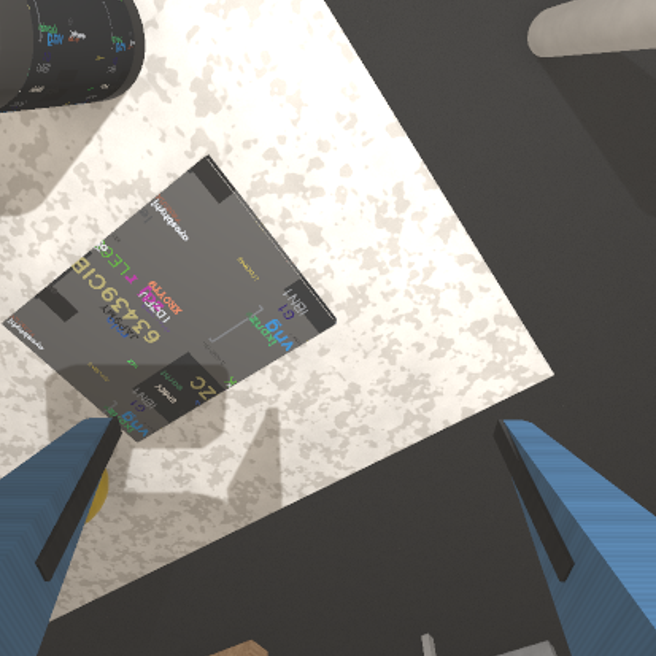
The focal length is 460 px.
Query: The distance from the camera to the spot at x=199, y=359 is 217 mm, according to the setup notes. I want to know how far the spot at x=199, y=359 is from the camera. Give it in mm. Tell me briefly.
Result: The depth at the spot at x=199, y=359 is 217 mm.
